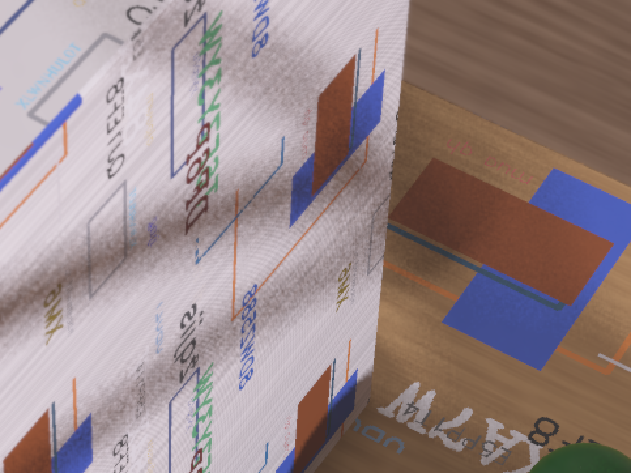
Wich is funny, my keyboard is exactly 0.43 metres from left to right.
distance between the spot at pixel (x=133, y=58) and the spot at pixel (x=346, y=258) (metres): 0.15
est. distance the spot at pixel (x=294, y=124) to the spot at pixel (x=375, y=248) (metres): 0.09
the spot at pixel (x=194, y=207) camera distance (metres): 0.54
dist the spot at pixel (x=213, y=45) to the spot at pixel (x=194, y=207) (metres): 0.04
